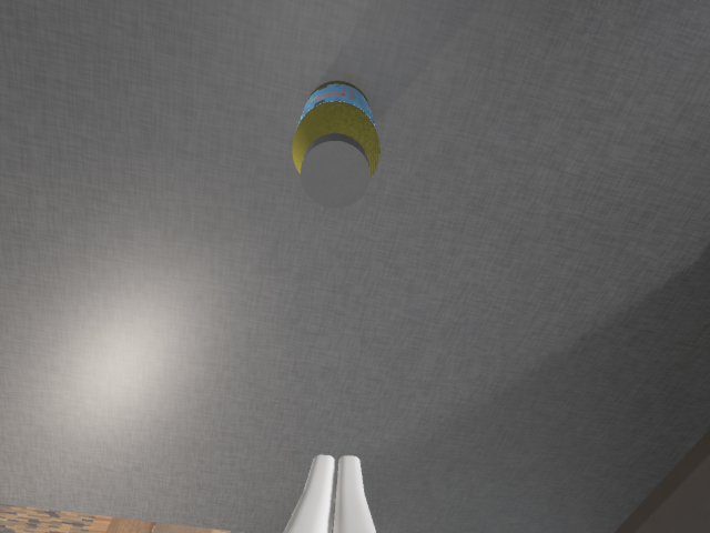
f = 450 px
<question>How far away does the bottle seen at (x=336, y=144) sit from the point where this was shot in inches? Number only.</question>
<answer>7.4</answer>
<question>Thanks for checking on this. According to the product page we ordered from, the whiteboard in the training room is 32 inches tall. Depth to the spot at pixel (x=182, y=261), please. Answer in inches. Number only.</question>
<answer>13.8</answer>
